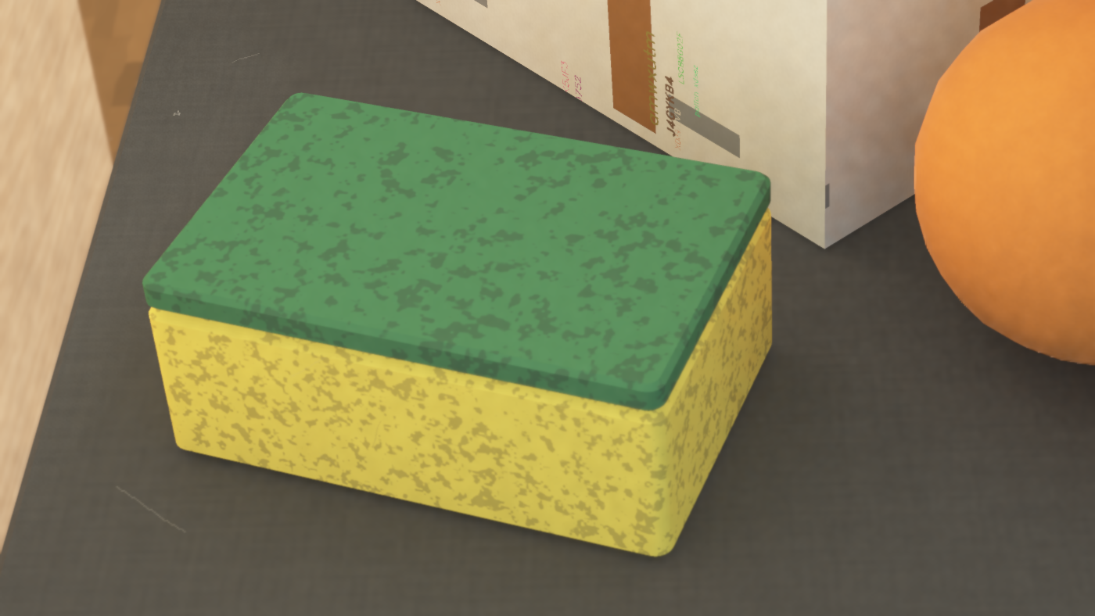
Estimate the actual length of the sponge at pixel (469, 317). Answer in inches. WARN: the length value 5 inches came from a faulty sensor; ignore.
4.3 inches.

